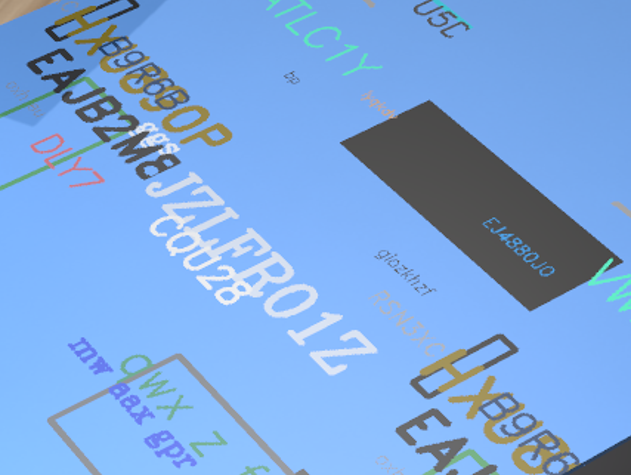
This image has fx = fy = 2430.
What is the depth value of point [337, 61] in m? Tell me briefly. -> The camera sees point [337, 61] at a depth of 0.475 meters.
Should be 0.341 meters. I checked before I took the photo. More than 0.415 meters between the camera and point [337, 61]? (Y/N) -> N
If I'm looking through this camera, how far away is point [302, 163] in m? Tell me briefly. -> Seen from the camera, point [302, 163] lies at a depth of 0.325 meters.
